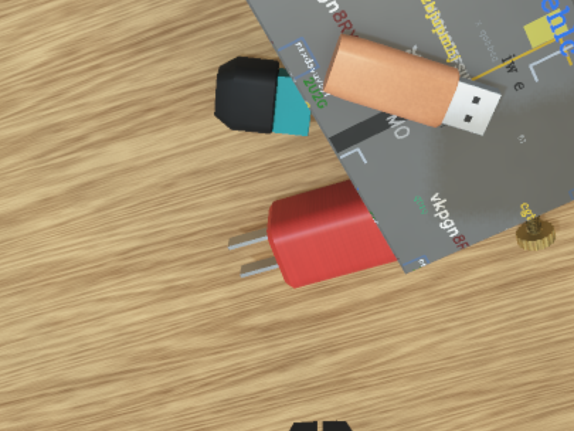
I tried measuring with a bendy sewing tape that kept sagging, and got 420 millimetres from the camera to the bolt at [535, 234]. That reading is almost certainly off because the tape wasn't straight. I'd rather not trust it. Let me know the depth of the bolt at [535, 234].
Around 317 millimetres.
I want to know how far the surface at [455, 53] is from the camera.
It's 217 millimetres away.
